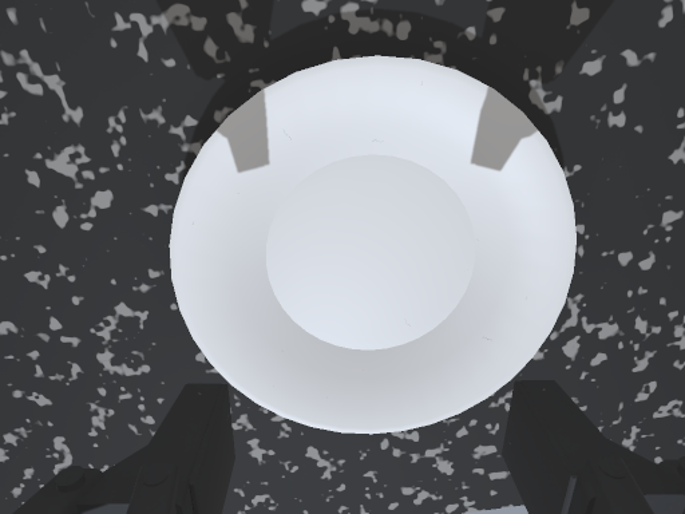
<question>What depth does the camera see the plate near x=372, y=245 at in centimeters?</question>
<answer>about 19 centimetres</answer>
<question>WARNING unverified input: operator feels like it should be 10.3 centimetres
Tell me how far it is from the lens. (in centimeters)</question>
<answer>about 19 centimetres</answer>
